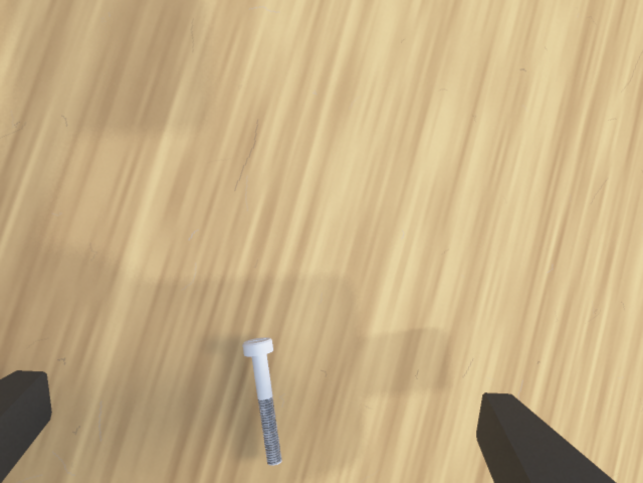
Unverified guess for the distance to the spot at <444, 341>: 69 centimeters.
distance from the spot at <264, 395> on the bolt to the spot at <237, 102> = 8 centimeters
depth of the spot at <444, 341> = 15 centimeters
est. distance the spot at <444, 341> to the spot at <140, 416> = 9 centimeters
